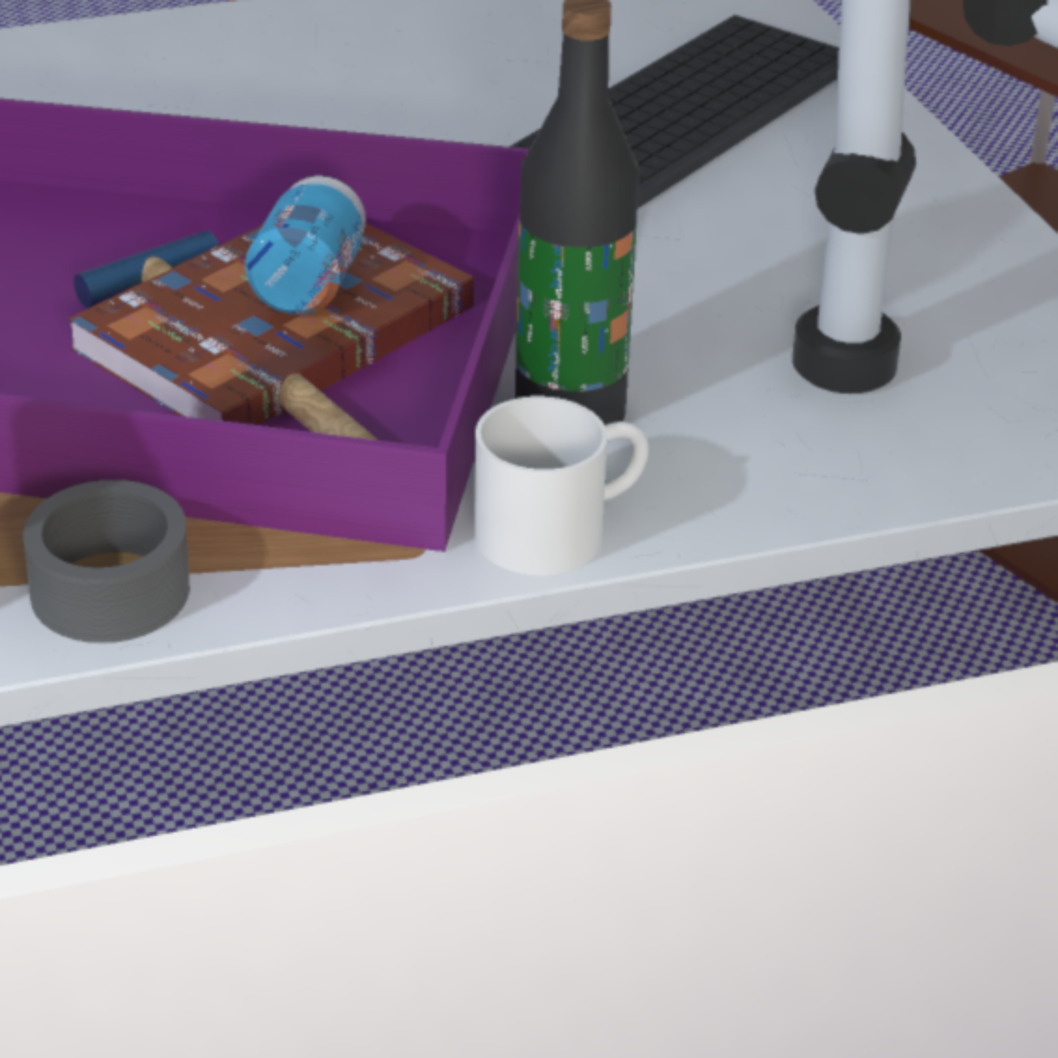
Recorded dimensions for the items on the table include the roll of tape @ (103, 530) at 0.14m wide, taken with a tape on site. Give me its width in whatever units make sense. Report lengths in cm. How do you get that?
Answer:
Real span = 14.0 cm, as given
Answer: 14.0 cm
